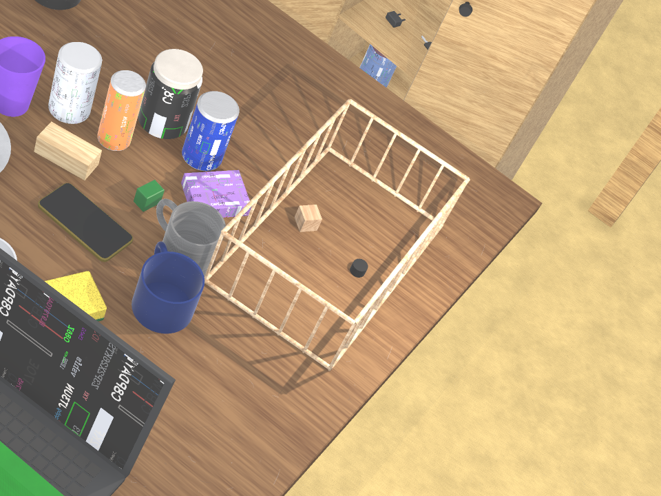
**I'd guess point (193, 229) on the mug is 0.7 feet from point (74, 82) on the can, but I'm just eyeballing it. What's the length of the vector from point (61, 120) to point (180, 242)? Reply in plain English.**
About 1.1 feet apart.

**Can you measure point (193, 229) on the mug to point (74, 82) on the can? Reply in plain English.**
Just about 0.9 feet.

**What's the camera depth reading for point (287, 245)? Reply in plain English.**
That's 6.8 feet.

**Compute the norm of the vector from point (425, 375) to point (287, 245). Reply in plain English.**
That's roughly 2.7 feet.

